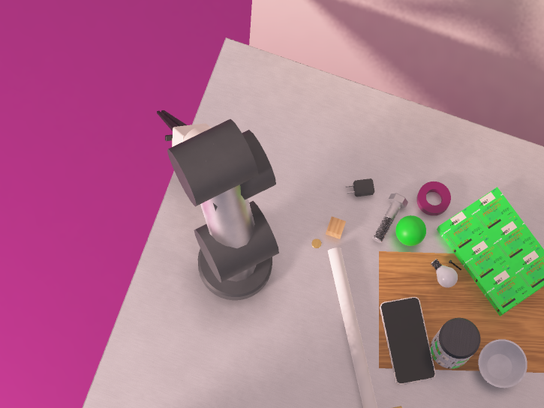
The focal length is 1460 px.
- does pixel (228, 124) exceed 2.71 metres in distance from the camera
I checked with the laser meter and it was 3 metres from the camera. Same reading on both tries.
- yep
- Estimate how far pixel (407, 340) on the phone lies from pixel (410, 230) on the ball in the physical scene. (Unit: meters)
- approximately 0.26 metres
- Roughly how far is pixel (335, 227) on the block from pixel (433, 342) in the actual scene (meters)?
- approximately 0.35 metres
